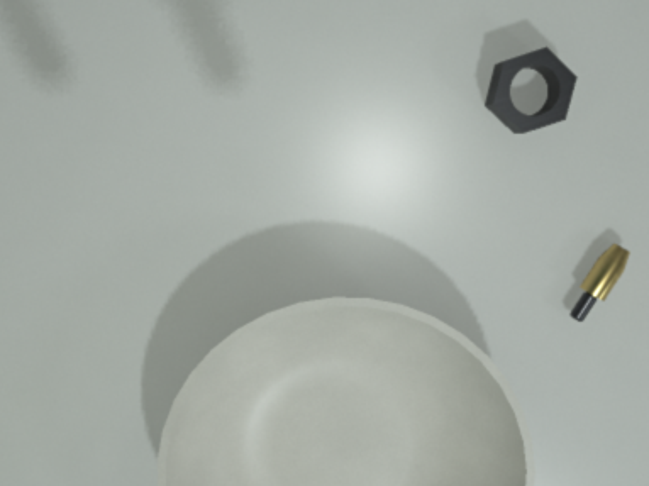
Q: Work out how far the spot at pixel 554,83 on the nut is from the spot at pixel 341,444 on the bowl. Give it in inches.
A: 6.1
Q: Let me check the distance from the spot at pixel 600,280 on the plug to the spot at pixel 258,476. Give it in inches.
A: 5.8
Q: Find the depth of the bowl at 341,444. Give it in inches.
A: 11.3
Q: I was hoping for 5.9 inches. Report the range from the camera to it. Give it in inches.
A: 11.3
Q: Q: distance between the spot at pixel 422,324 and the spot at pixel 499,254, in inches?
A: 1.8
